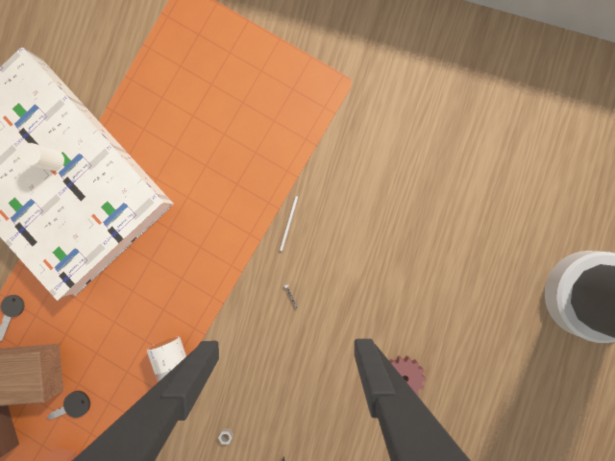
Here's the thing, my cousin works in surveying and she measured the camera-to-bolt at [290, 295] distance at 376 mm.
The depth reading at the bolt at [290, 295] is 376 mm.
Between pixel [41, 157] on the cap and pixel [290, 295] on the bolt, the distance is 264 mm.
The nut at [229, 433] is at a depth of 374 mm.
